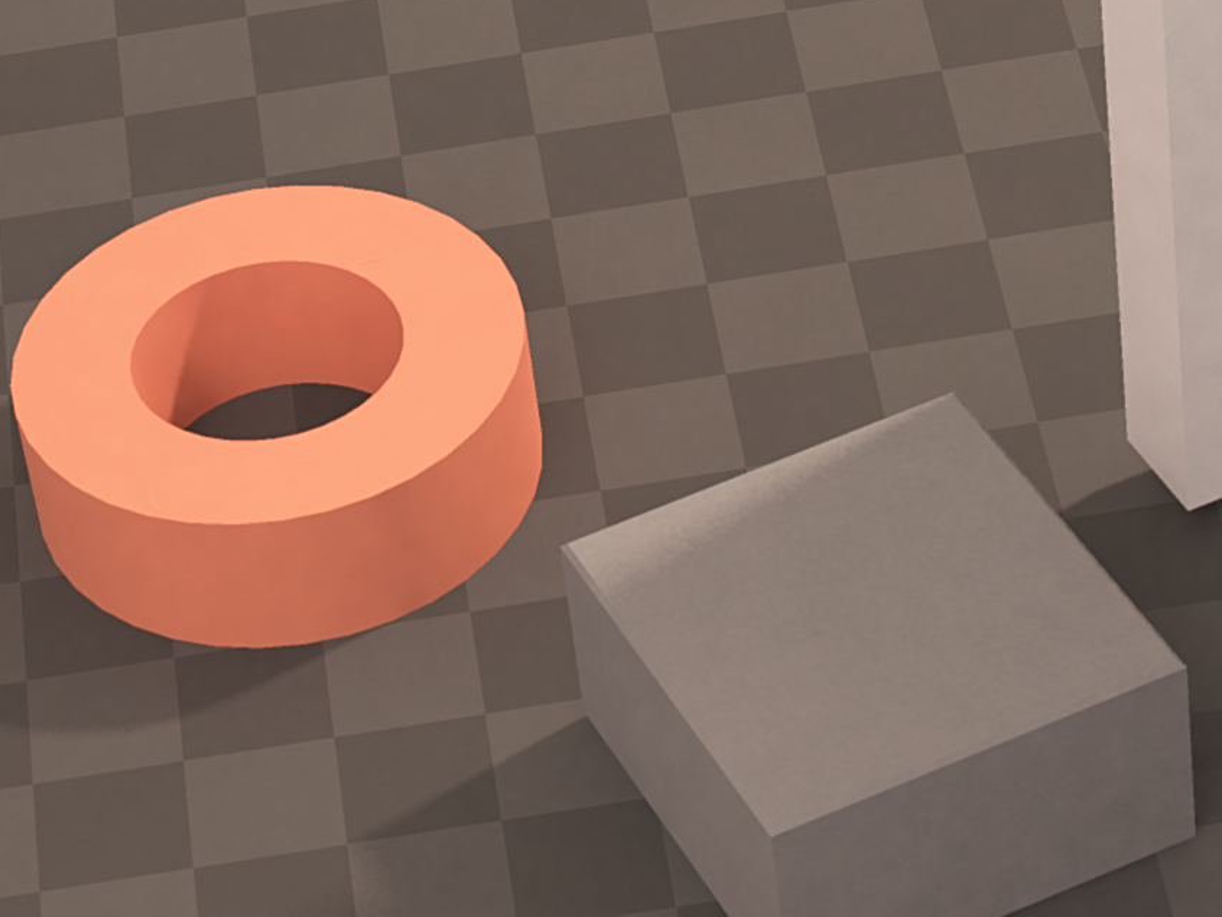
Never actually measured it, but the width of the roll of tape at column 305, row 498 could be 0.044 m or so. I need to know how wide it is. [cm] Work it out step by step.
Distance ≈ 65.9 cm
Opposite edges: (27, 467), (530, 366)
Size in the image = √((530 - 27)² + (467 - 366)²) = 513 px
Focal length ≈ 5770 px
Actual size = distance · size in the image / focal length = 65.9 · 513 / 5770 = 5.9 cm
